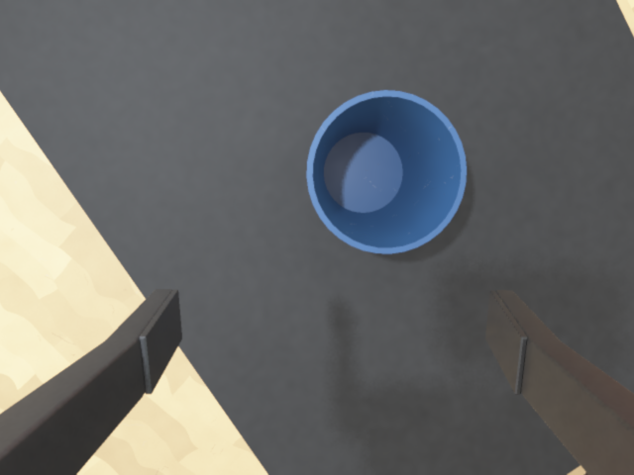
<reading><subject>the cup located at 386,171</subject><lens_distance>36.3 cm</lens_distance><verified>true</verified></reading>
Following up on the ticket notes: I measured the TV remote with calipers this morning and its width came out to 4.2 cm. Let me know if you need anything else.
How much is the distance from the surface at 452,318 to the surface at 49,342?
26.3 cm

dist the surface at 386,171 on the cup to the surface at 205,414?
20 cm

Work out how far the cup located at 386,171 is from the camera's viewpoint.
36.3 cm

